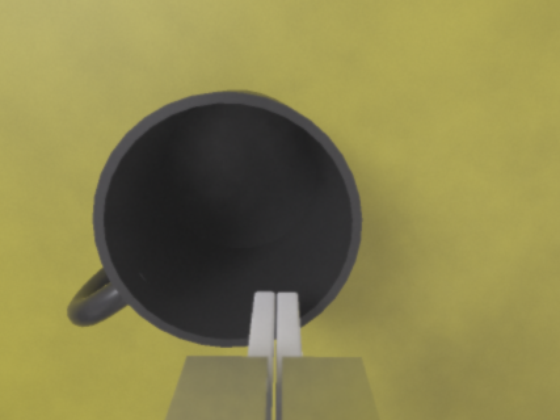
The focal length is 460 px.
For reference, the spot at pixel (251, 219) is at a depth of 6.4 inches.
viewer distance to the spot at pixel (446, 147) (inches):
6.4
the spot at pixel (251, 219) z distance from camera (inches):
6.4
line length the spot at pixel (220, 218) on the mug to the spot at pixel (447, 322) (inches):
3.9
